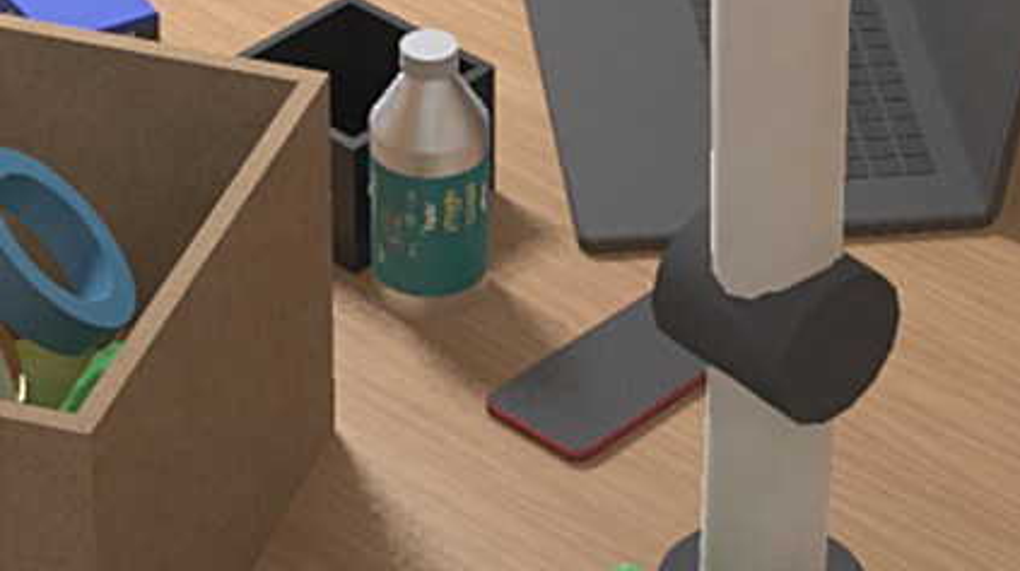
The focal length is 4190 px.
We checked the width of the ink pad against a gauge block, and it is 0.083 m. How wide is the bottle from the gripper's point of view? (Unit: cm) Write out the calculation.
Depth ≈ 222.0 cm
Opposite edges: (372, 174), (488, 174)
Apparent size = 488 − 372 = 116 px
Real size = depth × apparent size ÷ focal length = 222.0 × 116 ÷ 4190 = 6.1 cm
